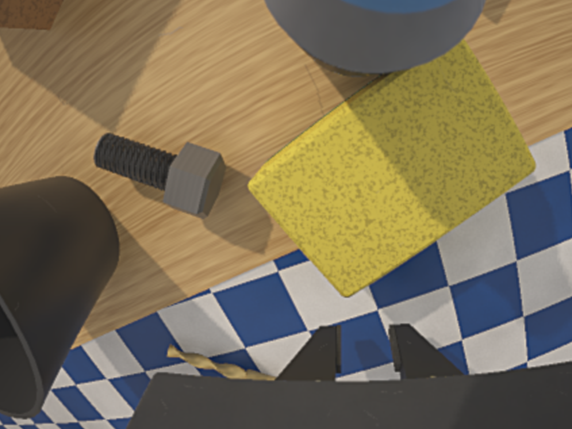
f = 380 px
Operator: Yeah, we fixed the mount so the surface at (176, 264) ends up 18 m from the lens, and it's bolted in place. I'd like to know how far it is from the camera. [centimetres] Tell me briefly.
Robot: That 18 m doesn't fit this picture. I'd estimate 17.8 centimeters.
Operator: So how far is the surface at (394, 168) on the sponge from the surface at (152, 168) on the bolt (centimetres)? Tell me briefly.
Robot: approx 9.1 centimeters
